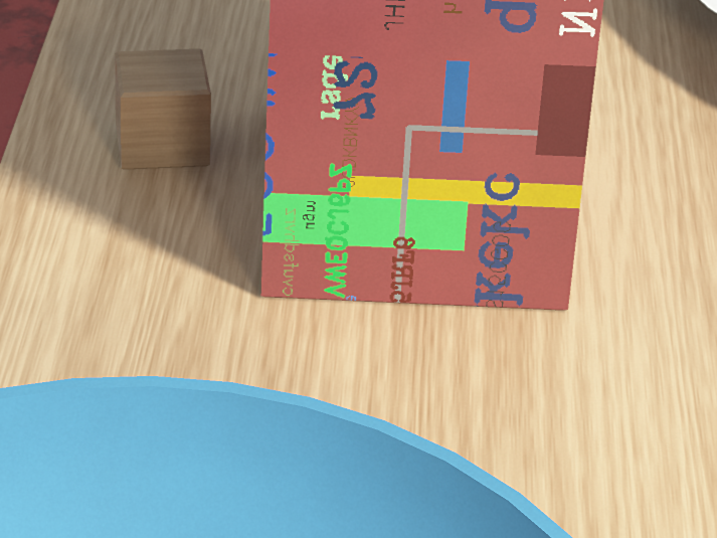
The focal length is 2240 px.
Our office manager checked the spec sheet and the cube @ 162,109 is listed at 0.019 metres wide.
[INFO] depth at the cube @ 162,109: 0.45 metres
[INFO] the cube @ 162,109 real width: 0.019 metres
